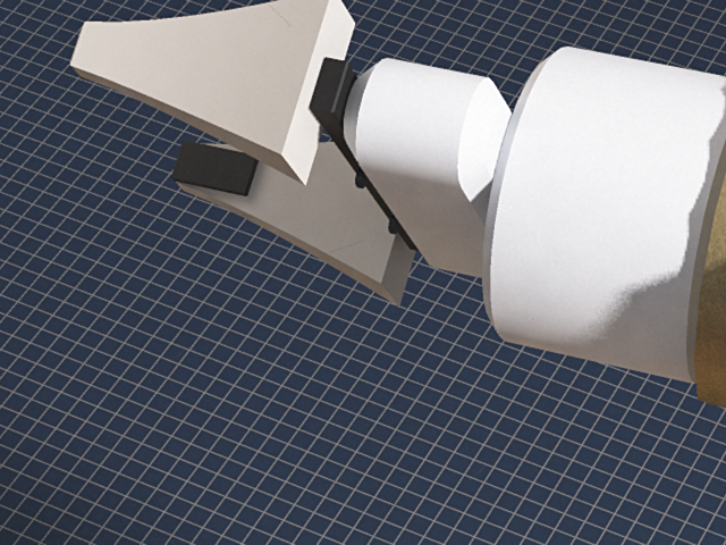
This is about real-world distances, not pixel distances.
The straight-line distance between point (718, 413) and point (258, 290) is 34.9 centimetres.
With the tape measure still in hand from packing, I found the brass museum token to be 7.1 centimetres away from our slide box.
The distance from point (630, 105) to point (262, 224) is 12.8 centimetres.
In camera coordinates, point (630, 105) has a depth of 60.5 centimetres.
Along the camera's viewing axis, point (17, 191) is 208.7 centimetres out.
